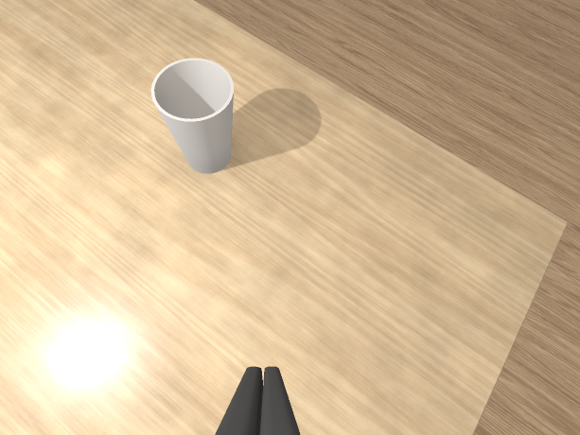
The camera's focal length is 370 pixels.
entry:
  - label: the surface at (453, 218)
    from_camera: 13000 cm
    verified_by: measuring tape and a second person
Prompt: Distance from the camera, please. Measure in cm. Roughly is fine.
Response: About 44 cm, going by the photo. Is 13000 cm a typo?

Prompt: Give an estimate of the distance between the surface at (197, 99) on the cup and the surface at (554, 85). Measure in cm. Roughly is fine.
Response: roughly 206 cm

